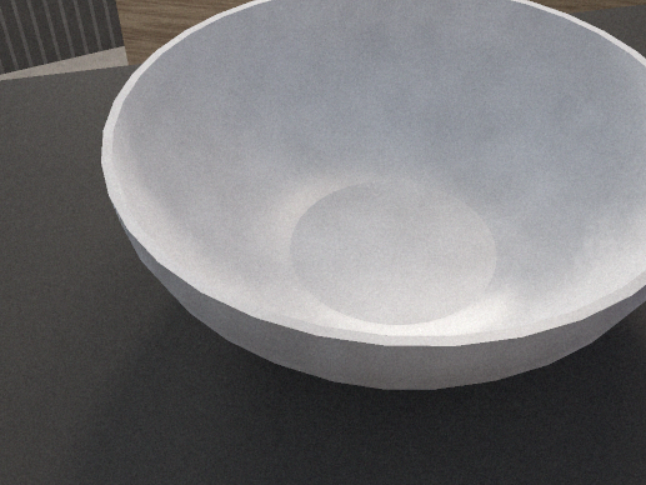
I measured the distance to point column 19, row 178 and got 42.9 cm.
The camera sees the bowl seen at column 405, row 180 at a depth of 41.5 cm.
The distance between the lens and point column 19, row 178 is 42.9 cm.
